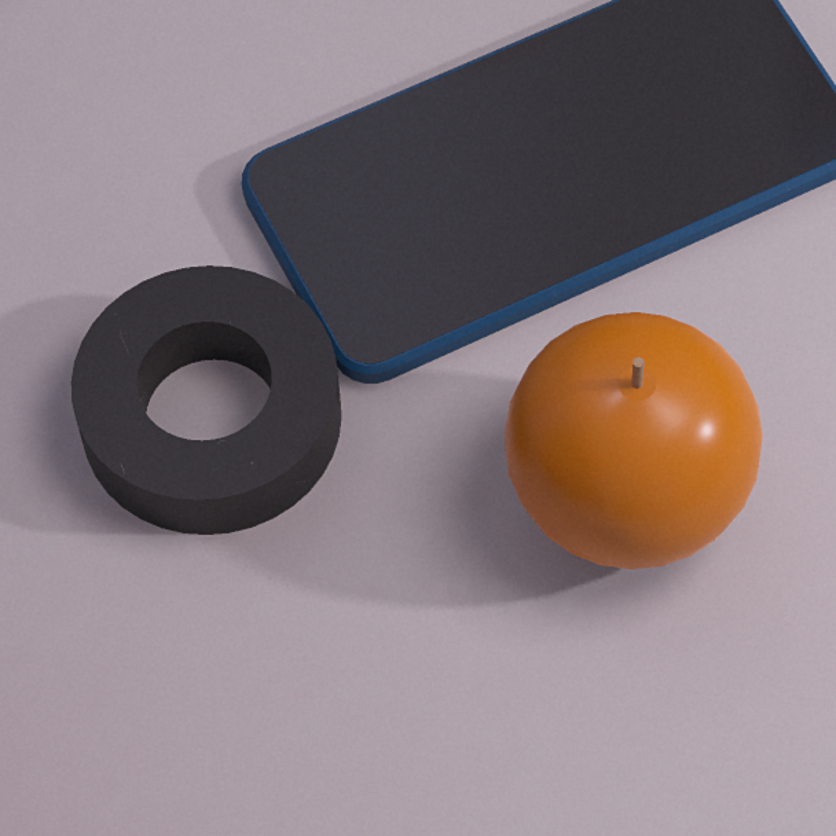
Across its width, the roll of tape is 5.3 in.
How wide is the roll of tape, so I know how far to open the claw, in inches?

5.3 in.

